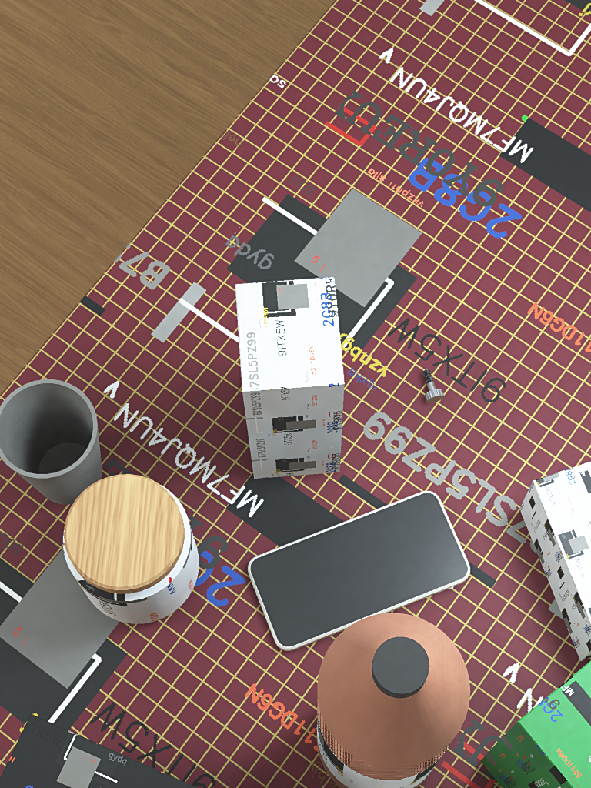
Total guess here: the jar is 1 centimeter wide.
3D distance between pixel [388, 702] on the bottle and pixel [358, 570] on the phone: 30.9 centimeters
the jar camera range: 101.6 centimeters
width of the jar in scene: 8.7 centimeters
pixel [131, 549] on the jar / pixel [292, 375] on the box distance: 17 centimeters
